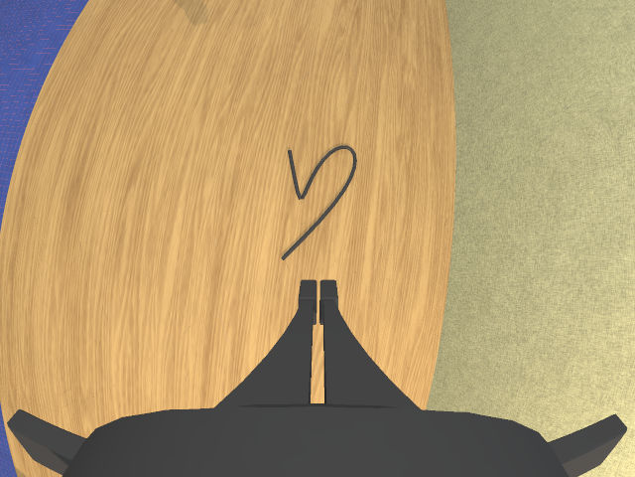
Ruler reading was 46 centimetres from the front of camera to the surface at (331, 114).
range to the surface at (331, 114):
46 centimetres
